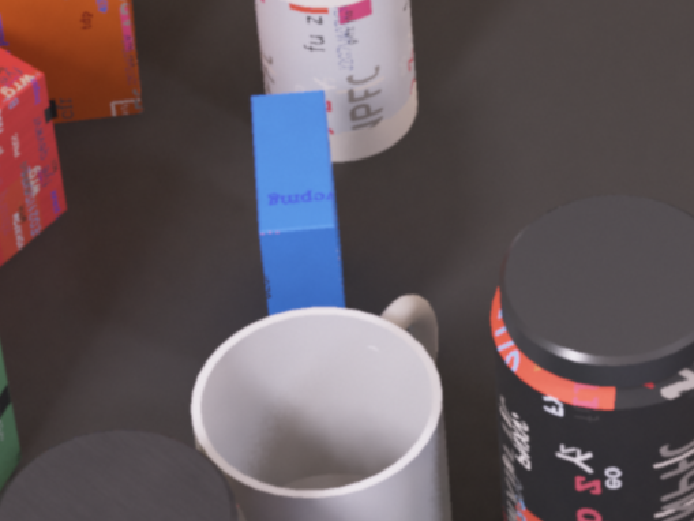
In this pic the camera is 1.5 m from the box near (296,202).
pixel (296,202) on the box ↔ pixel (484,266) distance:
0.1 m
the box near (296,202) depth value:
1.5 m
